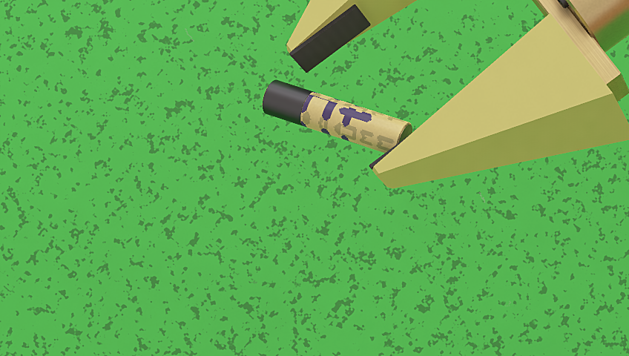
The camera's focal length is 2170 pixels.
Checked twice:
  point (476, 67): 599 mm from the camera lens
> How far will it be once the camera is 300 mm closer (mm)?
It works out to 299 mm.
